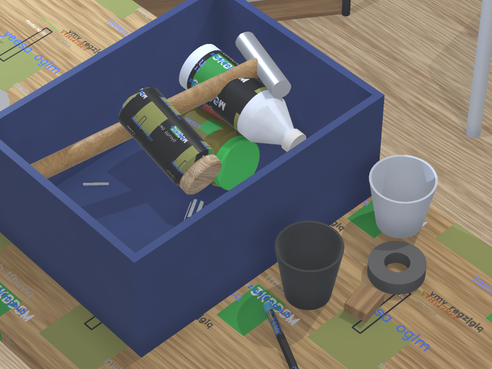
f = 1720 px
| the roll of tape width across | 0.07 m |
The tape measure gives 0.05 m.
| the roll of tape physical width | 0.05 m |
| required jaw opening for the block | 0.03 m |
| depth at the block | 1.49 m |
